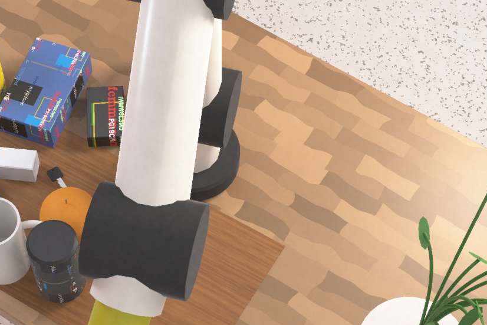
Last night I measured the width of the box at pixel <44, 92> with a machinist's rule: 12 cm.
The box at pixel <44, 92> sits 204 cm from the camera.
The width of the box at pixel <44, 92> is 12 cm.
